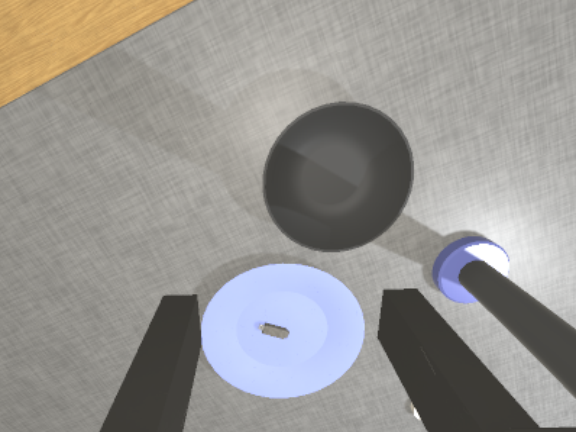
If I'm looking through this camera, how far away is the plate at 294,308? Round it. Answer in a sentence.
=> The distance between the lens and the plate at 294,308 is 19 in.
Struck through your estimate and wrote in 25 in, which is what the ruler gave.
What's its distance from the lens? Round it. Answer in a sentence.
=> The range from the camera to the plate at 294,308 is 25 in.
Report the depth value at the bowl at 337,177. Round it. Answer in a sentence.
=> Along the camera's viewing axis, the bowl at 337,177 is 22 in out.
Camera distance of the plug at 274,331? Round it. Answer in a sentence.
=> The distance between the lens and the plug at 274,331 is 25 in.
